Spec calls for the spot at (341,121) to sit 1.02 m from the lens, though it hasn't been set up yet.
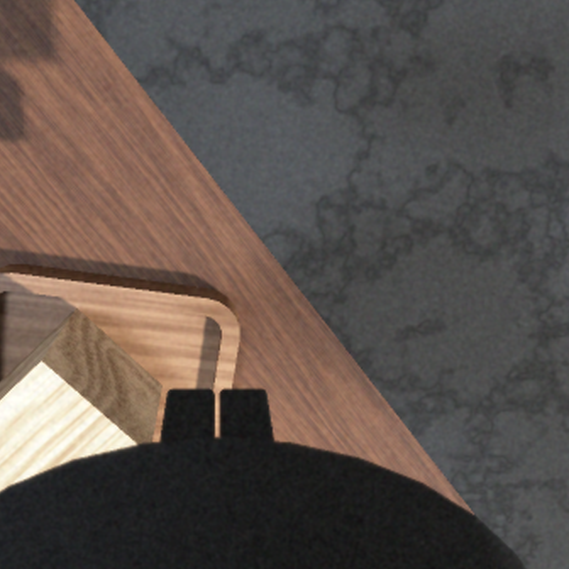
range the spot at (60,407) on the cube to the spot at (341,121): 0.13 m
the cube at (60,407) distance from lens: 0.17 m
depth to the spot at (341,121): 0.2 m
